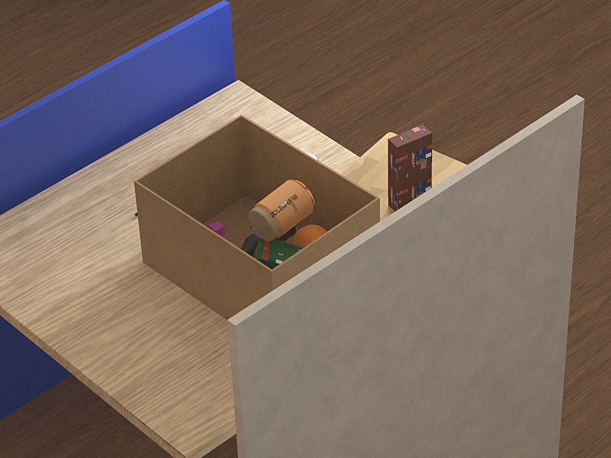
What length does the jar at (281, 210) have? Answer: Estimated 0.13 meters.
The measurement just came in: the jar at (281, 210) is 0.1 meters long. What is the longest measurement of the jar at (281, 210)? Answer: 0.1 meters, going by the figure you gave.
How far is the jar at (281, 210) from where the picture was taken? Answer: 2.99 meters.
